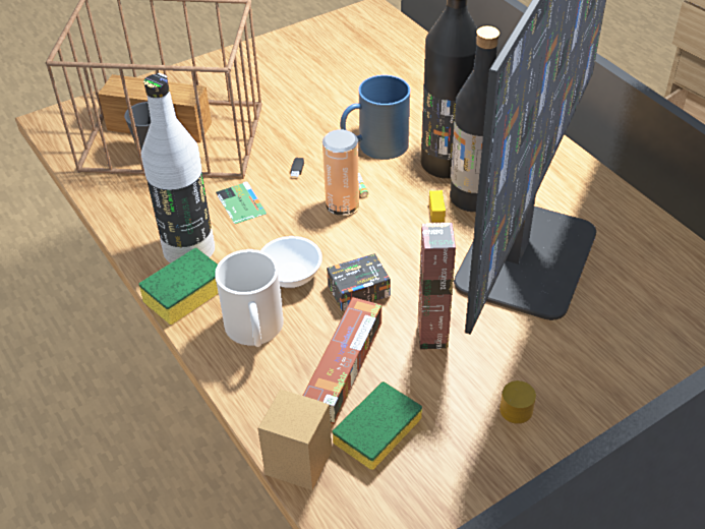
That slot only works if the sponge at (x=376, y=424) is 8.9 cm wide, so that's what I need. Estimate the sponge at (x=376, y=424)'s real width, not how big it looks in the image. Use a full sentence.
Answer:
The sponge at (x=376, y=424) measures 7 cm across.
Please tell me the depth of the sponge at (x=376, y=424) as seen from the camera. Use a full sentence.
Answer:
The distance from the camera to the sponge at (x=376, y=424) is 117.3 cm.
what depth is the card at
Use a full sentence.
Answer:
Seen from the camera, the card lies at a depth of 149.7 cm.
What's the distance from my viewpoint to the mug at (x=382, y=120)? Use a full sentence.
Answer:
The distance between the lens and the mug at (x=382, y=120) is 152.7 cm.
